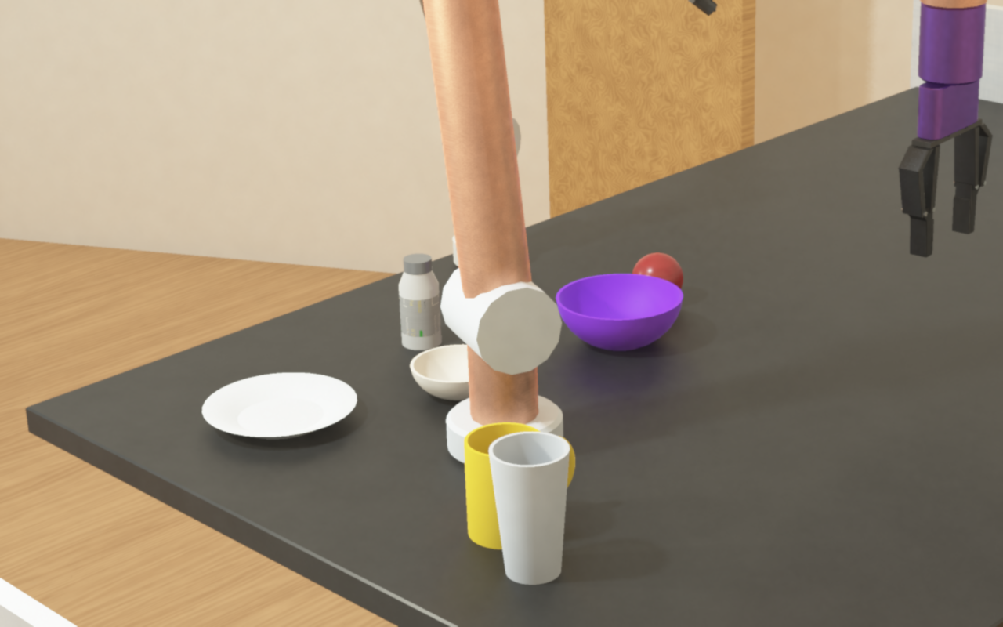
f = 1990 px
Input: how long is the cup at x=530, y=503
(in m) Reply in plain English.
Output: around 0.12 metres
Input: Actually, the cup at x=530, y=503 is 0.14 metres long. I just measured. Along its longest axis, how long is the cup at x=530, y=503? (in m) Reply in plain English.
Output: The answer is 0.14 metres.
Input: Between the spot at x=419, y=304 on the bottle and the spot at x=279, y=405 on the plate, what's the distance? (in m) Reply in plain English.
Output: Straight line: 0.23 metres.
